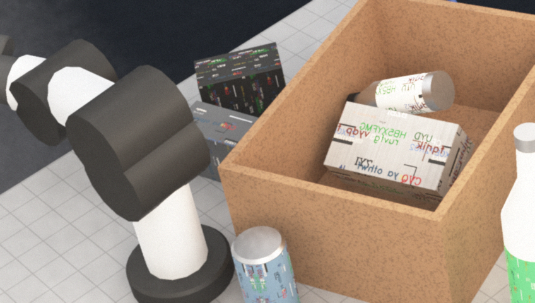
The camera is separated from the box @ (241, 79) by 6.8 ft.
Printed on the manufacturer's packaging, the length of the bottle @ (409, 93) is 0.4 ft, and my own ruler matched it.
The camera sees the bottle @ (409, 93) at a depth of 5.7 ft.
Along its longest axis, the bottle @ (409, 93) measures 0.4 ft.
